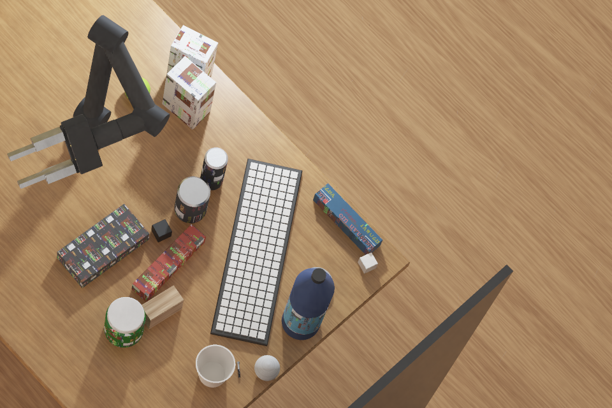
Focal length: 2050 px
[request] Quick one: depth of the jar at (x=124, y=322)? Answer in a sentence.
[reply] That's 14.6 feet.
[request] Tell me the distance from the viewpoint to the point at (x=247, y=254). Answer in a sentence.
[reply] The point at (x=247, y=254) sits about 15.3 feet away.
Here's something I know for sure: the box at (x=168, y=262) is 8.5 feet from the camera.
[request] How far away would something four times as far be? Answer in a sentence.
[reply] It works out to 34 feet.
